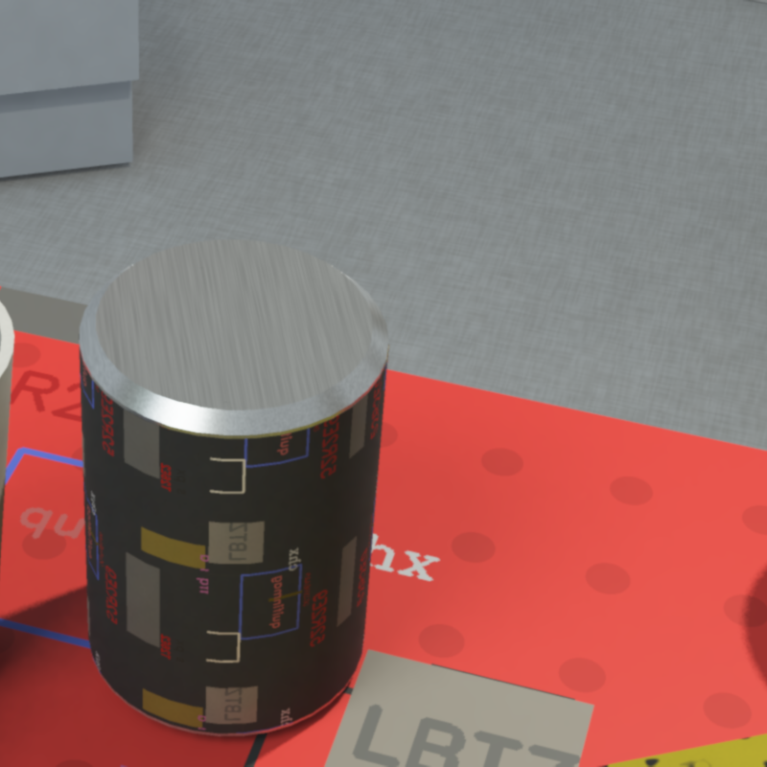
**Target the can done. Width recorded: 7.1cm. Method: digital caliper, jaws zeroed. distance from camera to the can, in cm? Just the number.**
49.3

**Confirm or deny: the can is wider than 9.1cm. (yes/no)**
no

